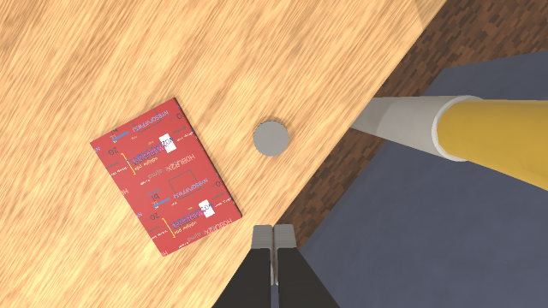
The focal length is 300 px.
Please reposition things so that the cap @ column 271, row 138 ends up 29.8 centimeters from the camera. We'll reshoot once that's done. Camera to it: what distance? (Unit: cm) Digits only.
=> 40.4
